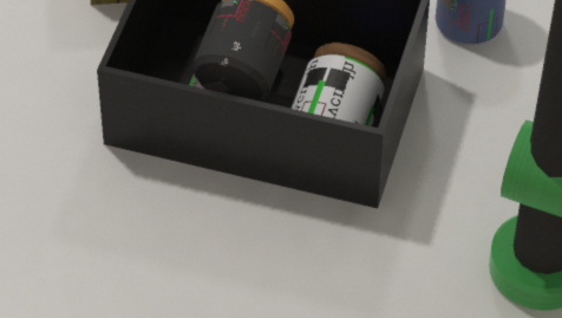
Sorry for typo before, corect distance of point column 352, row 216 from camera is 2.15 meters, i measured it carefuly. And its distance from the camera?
2.15 meters
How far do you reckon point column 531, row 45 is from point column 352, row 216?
0.31 meters
